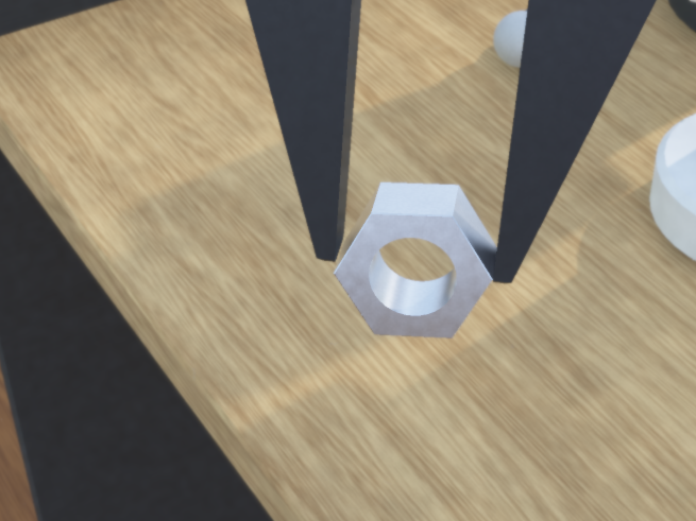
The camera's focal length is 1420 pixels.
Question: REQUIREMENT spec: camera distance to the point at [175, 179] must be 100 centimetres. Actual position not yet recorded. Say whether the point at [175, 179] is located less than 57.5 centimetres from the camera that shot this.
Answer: No.

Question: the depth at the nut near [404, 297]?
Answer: ~33.9 centimetres.

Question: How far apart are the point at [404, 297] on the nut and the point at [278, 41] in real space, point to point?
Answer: ~7.1 centimetres.

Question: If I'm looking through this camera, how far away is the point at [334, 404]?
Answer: ~65.9 centimetres.

